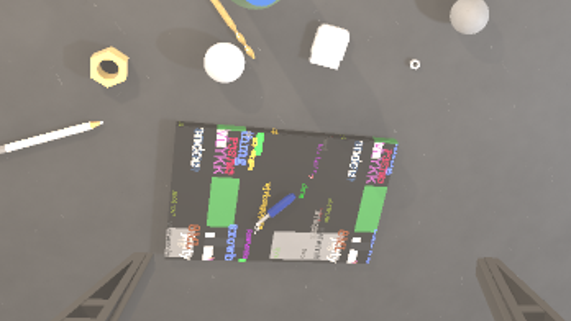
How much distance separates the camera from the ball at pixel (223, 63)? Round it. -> 20 in
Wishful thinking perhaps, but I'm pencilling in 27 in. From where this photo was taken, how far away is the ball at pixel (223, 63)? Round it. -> 20 in
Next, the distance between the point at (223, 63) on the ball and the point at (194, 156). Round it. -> 5 in
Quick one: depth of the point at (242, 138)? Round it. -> 23 in
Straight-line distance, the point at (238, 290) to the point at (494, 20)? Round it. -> 17 in
